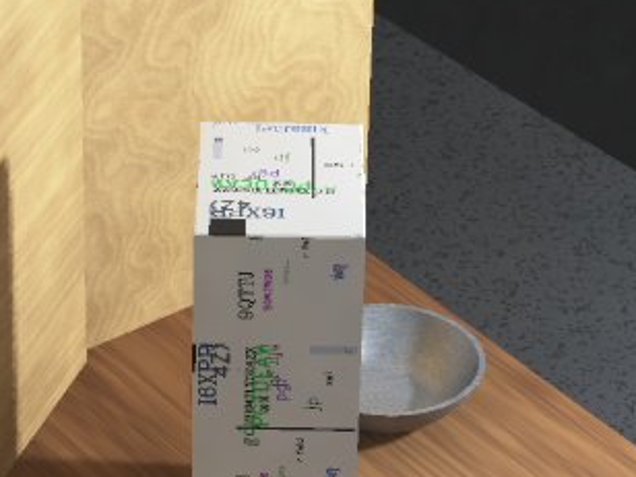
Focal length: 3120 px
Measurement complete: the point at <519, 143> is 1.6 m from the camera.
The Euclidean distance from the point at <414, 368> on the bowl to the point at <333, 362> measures 0.2 m.
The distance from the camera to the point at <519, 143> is 1.6 m.
